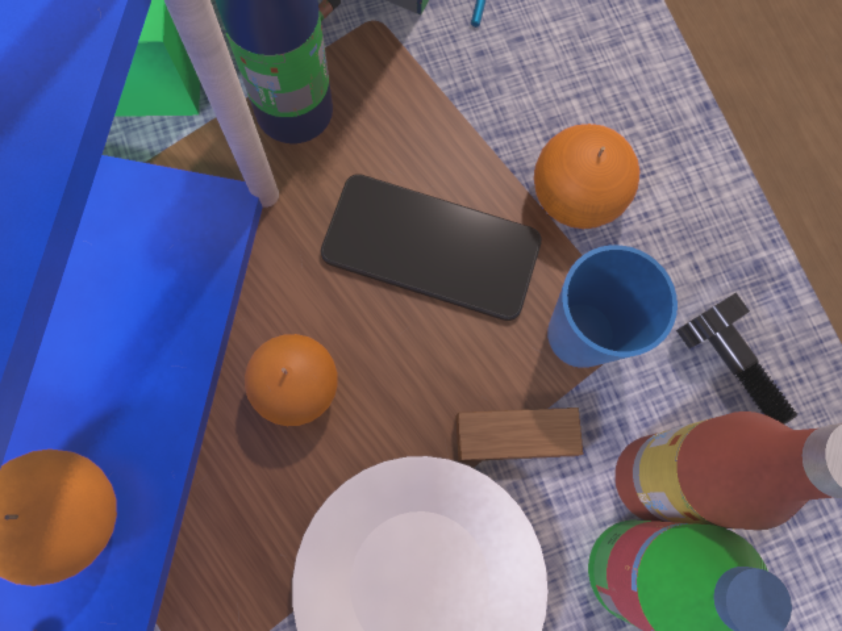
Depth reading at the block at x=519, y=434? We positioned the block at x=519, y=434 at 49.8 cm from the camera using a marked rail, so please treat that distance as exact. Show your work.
Distance from the camera = 49.8 cm (given)
No estimate is needed, so the answer is 49.8 cm.
